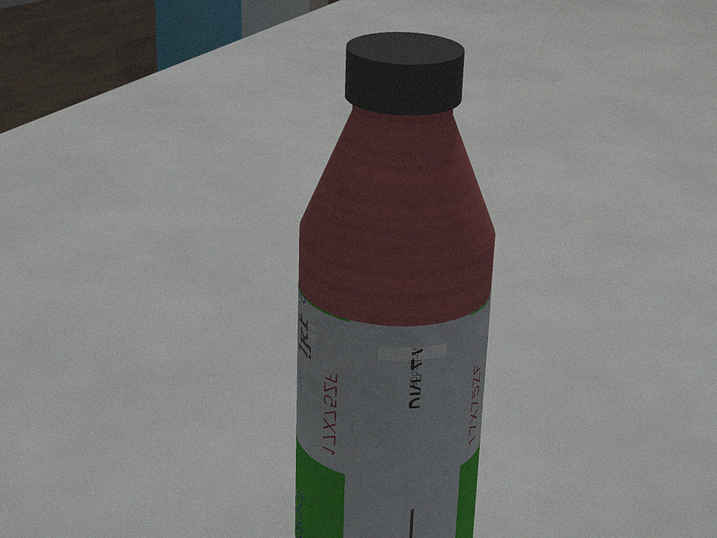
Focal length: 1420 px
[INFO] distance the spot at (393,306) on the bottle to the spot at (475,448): 5.9 cm
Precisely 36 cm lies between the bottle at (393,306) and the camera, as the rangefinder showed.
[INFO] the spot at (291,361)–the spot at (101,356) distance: 7.3 cm
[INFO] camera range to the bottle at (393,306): 36 cm
